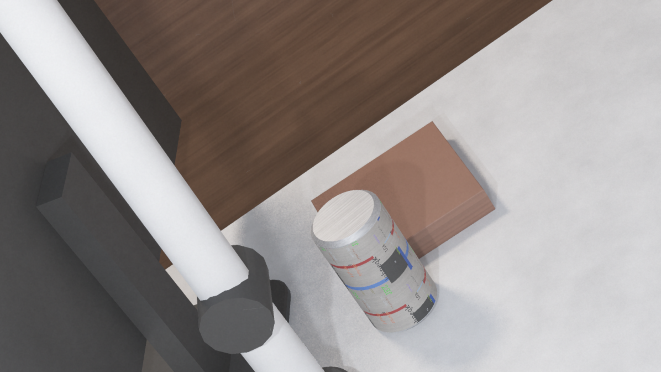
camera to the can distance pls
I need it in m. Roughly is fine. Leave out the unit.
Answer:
1.5
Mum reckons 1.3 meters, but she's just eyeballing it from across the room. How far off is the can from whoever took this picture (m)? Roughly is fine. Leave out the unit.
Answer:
1.5
